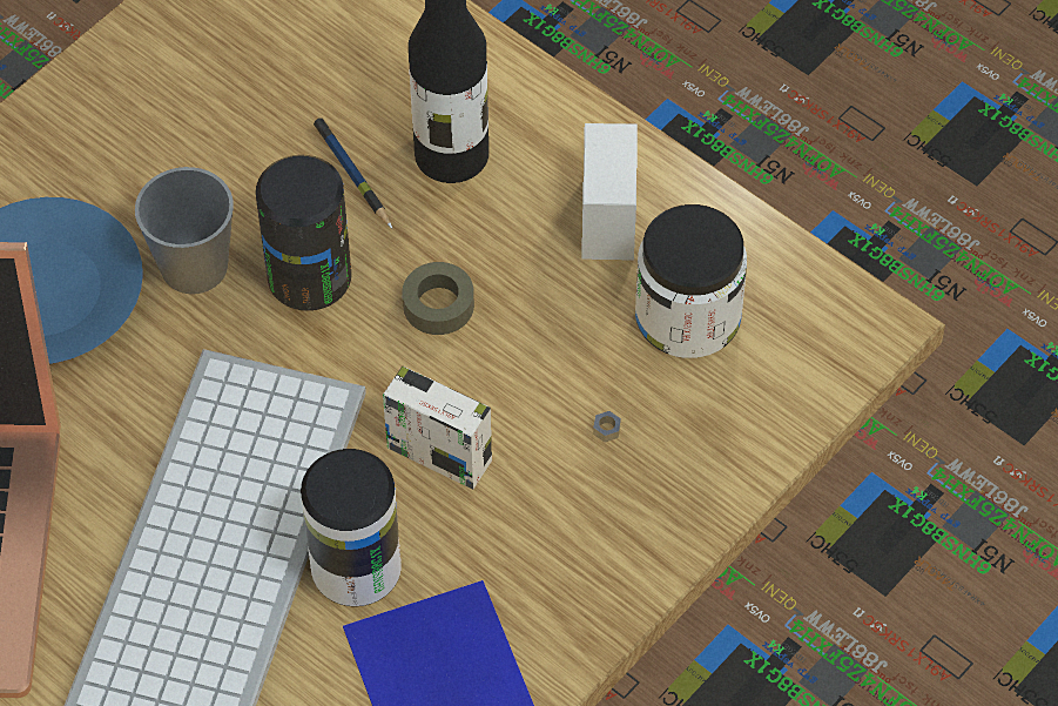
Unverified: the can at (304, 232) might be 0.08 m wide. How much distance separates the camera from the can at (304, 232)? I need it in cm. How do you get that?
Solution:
True size ≈ 6.4 cm
Endpoints: (262, 236), (347, 228)
Size in the image = sqrt((347 - 262)^2 + (236 - 228)^2) = 85 px
Focal length ≈ 2960 px
Depth = focal length * true size / size in the image = 2960 * 6.4 / 85 = 222.9 cm
